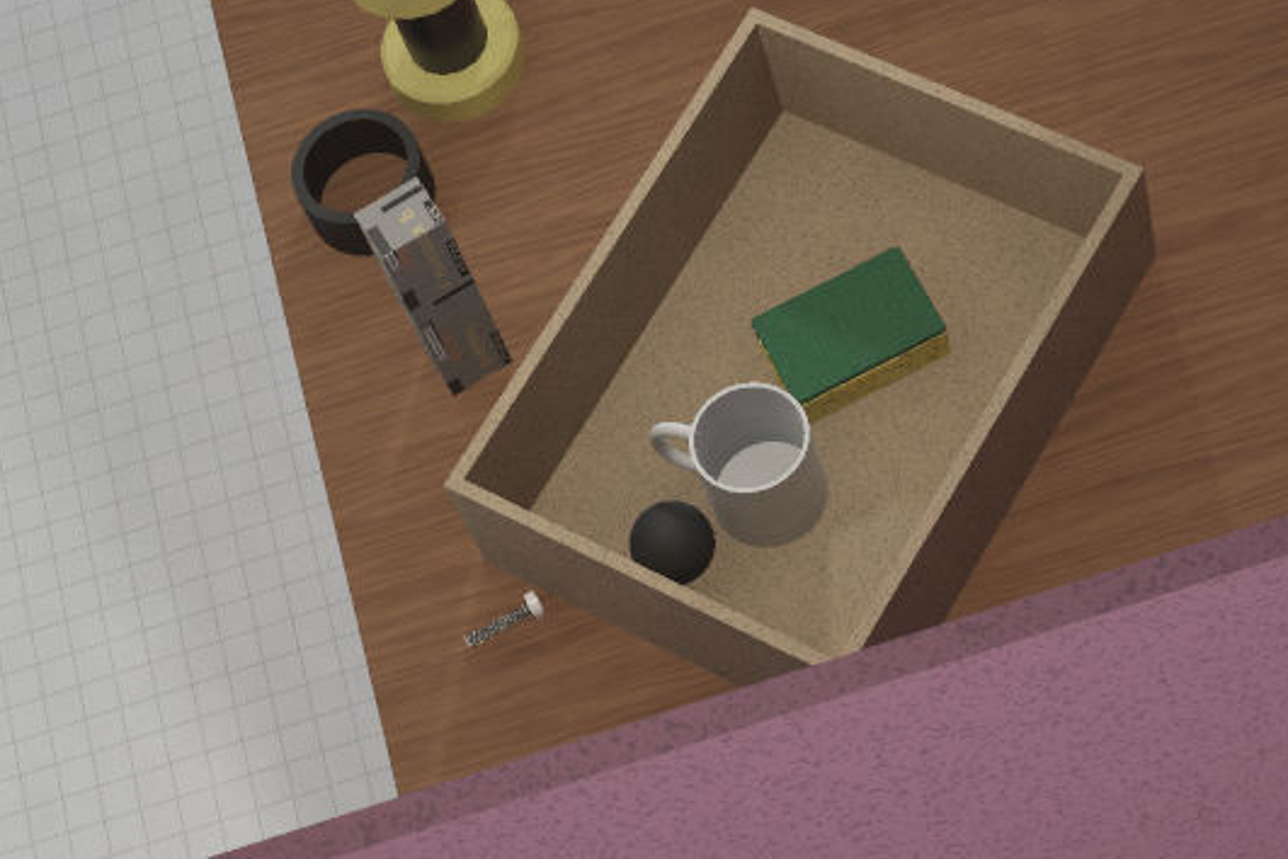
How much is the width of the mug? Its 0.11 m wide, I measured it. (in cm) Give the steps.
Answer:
Actual size ≈ 11.0 cm, as given
There's nothing to calculate: the width is 11.0 cm.
